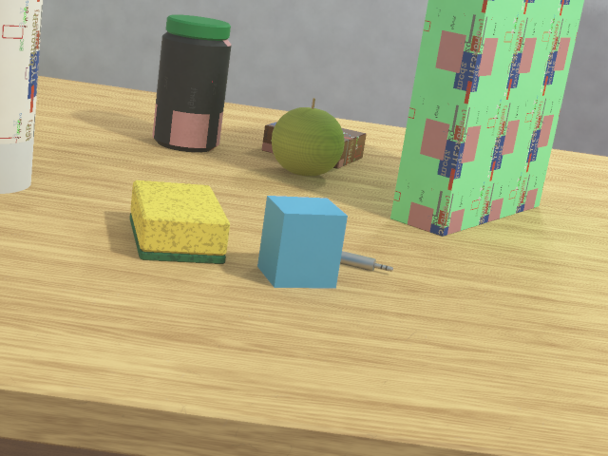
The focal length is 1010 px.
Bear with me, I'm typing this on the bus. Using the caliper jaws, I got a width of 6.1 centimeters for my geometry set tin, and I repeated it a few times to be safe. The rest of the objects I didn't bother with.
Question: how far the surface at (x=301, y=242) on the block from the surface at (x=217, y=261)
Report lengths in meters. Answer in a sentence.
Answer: It's about 0.068 m.

